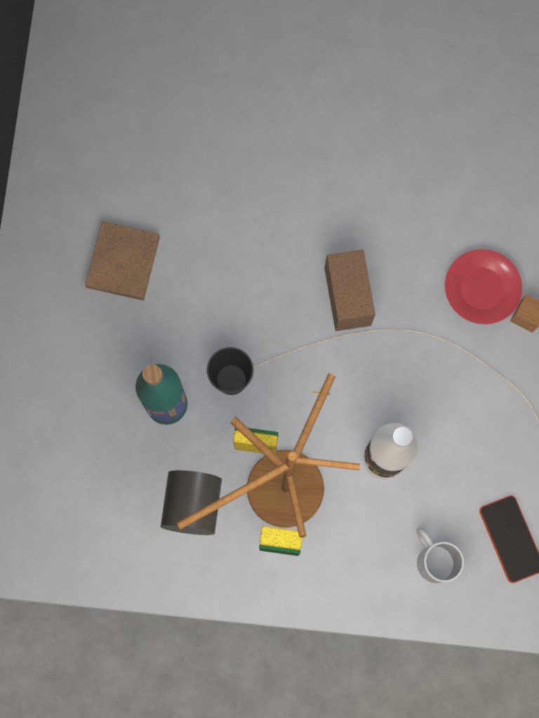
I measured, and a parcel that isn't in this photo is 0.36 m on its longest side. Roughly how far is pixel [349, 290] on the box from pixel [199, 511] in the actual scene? Just about 0.58 m.
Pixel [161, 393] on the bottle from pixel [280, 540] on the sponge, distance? About 0.31 m, straight-line.
